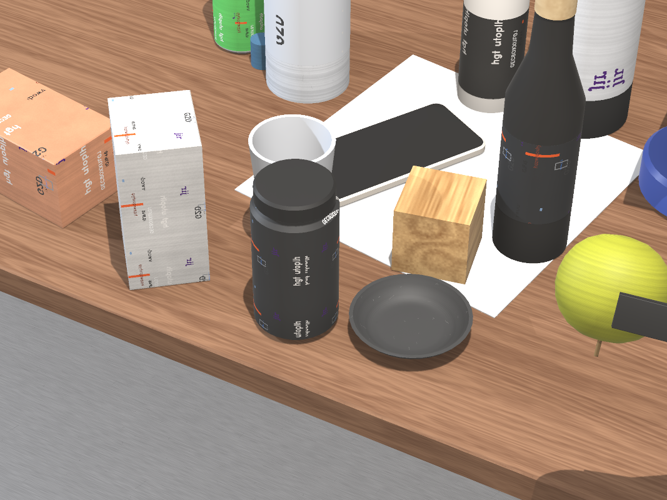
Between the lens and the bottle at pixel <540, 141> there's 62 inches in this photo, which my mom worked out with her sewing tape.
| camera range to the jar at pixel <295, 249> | 59 inches |
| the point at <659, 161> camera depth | 68.5 inches |
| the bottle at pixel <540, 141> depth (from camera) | 62 inches |
